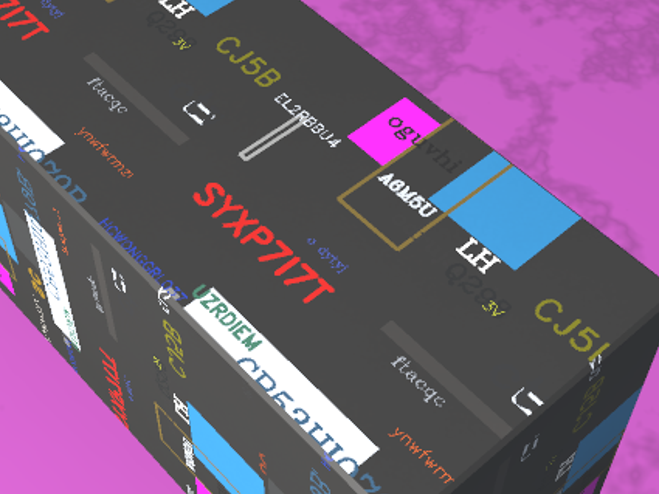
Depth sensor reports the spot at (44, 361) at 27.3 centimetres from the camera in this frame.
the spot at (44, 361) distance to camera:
27.3 centimetres
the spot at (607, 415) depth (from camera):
21.7 centimetres
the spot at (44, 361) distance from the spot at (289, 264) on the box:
9.2 centimetres
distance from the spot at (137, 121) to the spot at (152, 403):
5.3 centimetres
